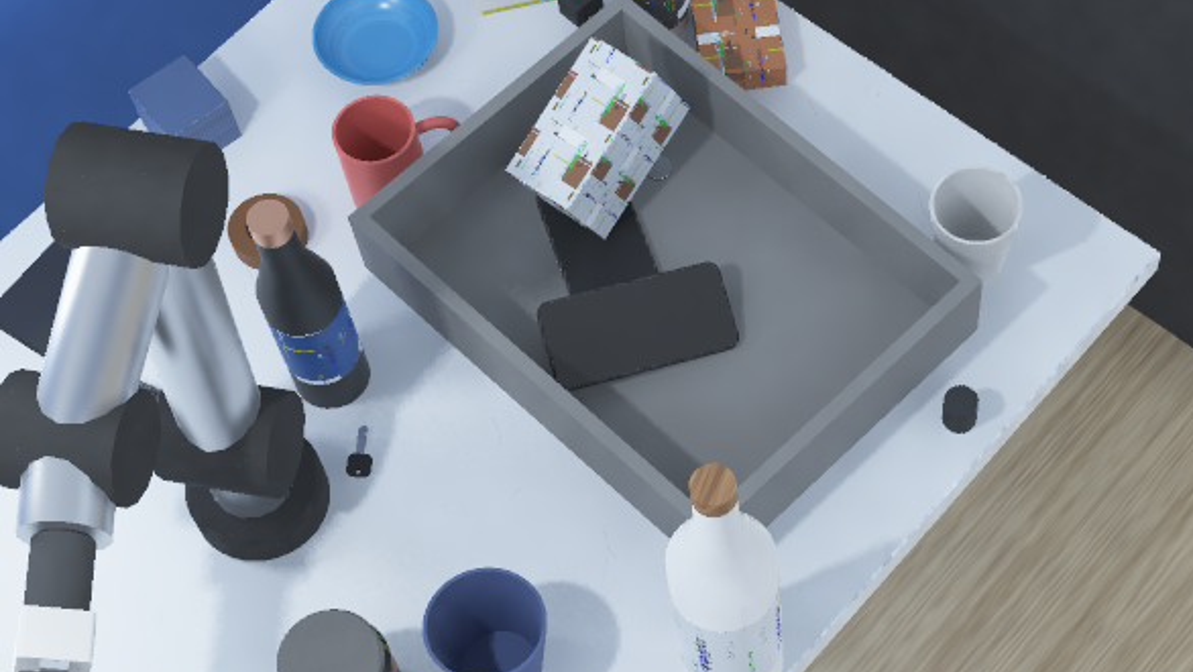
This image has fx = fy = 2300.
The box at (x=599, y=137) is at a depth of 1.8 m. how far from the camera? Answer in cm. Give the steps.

Distance from the camera ≈ 180.0 cm (your figure)
So the depth is 180.0 cm.
